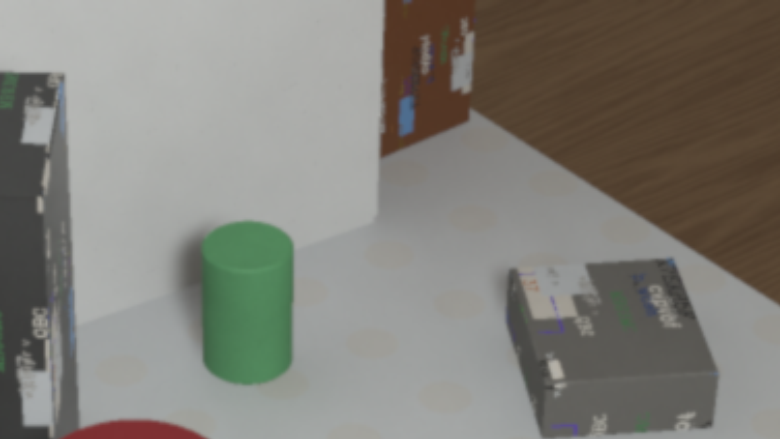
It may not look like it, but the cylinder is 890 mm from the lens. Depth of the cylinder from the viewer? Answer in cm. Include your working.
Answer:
Distance = 89.0 cm (as stated)
So the depth is 89.0 cm.
